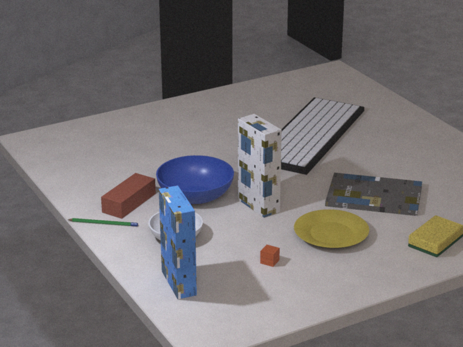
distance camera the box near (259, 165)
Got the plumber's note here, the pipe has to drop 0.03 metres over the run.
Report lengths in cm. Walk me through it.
Real size ≈ 19.6 cm
Endpoints: (259, 117), (259, 214)
Size in the image = 214 - 117 = 97 px
Focal length ≈ 1130 px
Distance from the camera = focal length * real size / size in the image = 1130 * 19.6 / 97 = 228.3 cm
